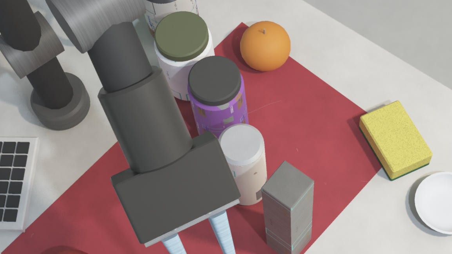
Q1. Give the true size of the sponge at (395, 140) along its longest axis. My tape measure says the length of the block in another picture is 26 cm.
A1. 9 cm

